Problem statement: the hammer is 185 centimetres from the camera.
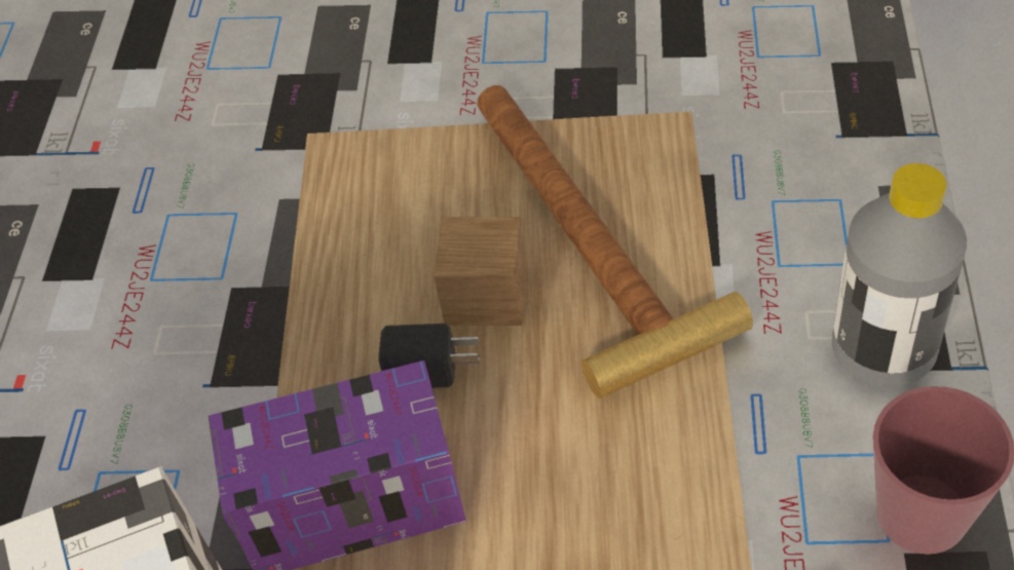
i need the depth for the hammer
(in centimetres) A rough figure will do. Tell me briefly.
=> The range from the camera to the hammer is 185 centimetres.
